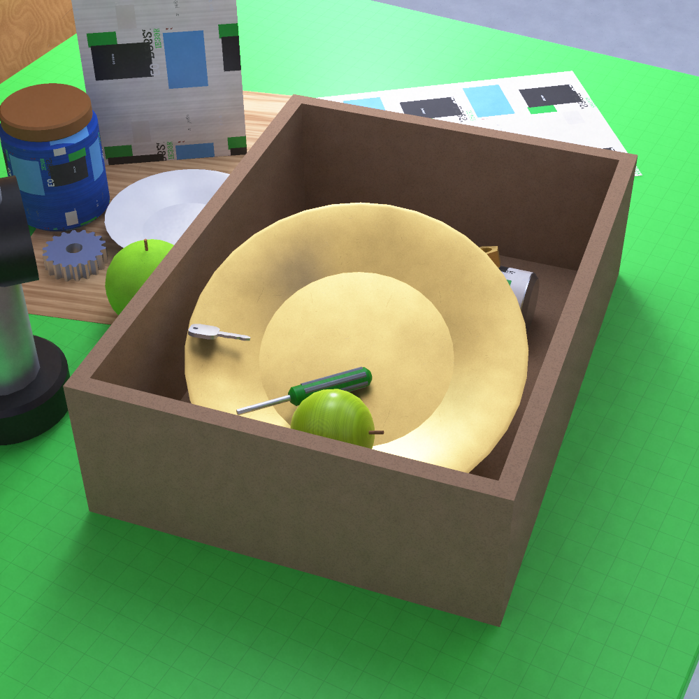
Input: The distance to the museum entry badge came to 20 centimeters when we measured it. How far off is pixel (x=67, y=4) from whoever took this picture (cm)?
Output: 157 centimeters
